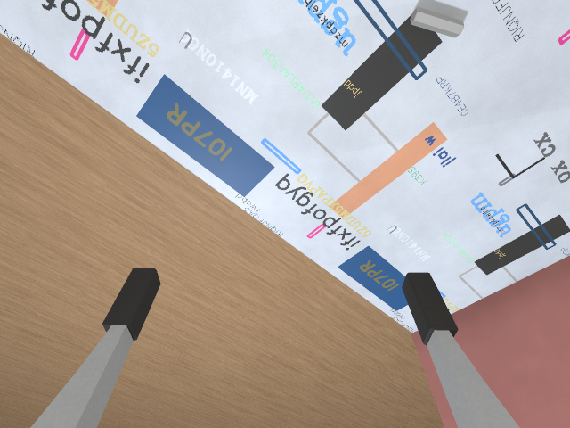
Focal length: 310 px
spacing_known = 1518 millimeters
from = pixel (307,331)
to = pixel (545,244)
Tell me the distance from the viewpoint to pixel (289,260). It's 1400 millimeters away.
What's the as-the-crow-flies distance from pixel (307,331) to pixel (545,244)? 1518 millimeters
